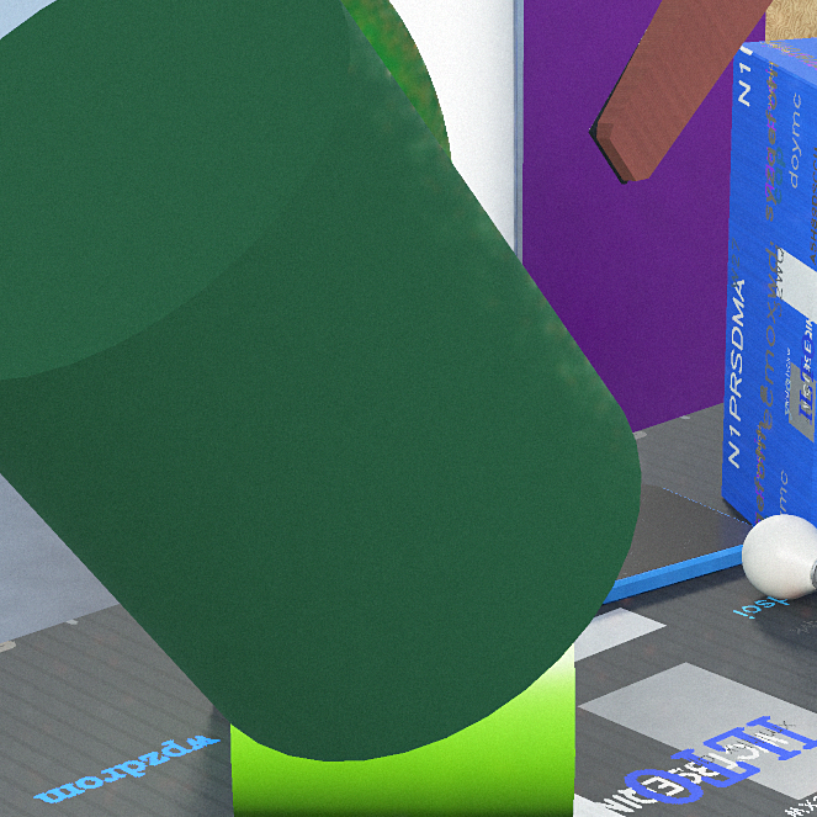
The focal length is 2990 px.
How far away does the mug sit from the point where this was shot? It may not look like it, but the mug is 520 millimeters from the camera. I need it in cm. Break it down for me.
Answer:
Distance from the camera = 52.0 cm (given)
There's nothing to calculate: the depth is 52.0 cm.
